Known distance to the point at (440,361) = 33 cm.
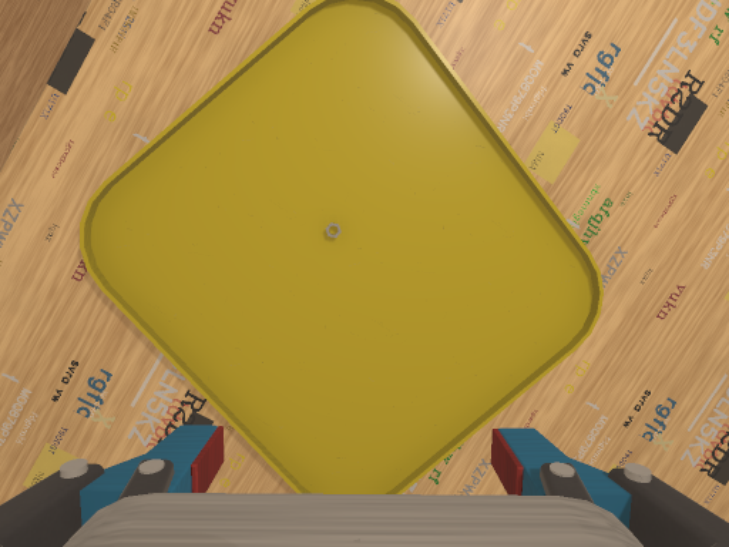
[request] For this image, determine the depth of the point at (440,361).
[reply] 33 cm
